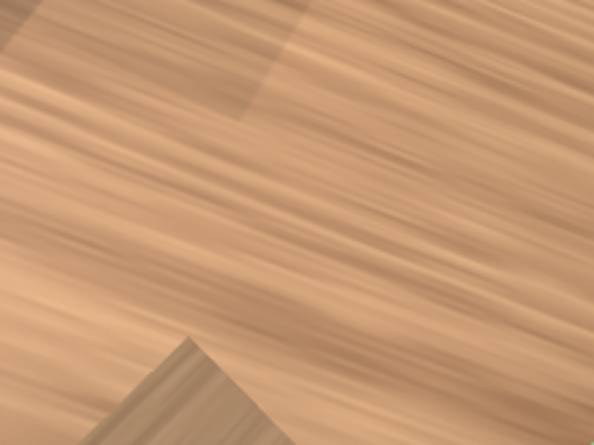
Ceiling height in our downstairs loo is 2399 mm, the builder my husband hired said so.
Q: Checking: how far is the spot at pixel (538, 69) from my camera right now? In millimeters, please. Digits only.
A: 216
